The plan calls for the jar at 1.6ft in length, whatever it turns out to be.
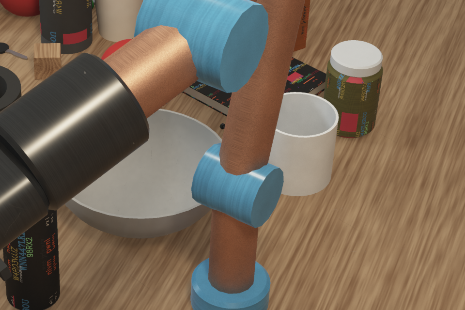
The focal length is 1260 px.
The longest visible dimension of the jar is 0.4ft.
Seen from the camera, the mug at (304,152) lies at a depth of 4.5ft.
